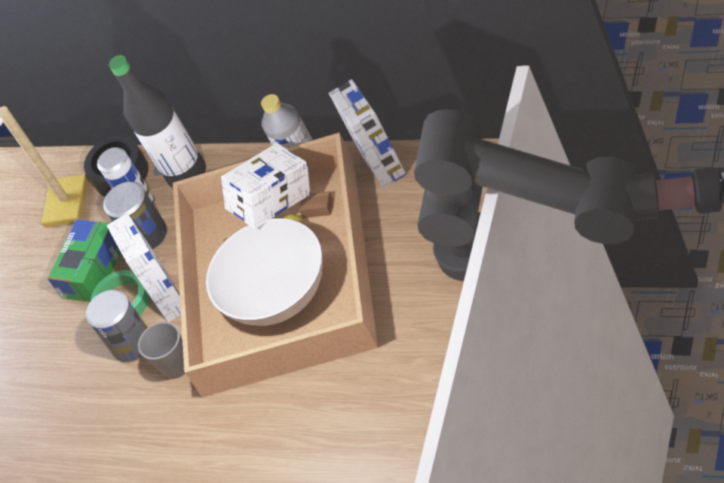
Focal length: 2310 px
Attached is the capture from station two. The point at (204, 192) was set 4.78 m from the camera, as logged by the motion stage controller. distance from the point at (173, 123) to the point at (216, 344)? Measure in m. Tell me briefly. Straight line: 0.48 m.
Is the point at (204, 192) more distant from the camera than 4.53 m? yes
